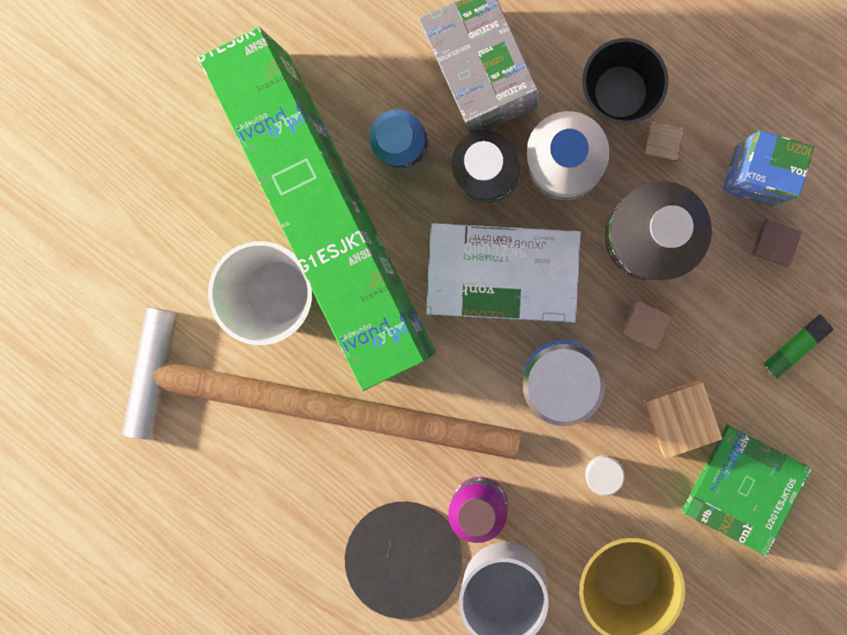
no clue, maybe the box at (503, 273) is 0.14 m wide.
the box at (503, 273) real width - 0.07 m
